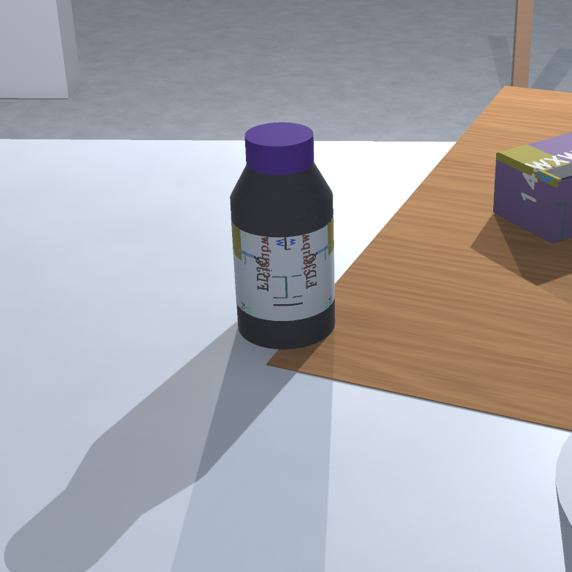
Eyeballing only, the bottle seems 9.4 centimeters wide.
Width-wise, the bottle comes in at 4.5 centimeters.
